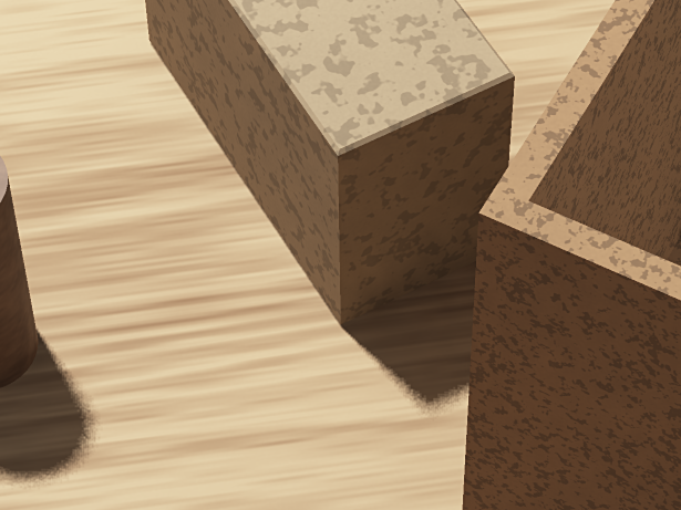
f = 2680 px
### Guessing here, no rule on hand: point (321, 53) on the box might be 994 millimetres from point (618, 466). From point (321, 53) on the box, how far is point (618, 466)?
~110 millimetres

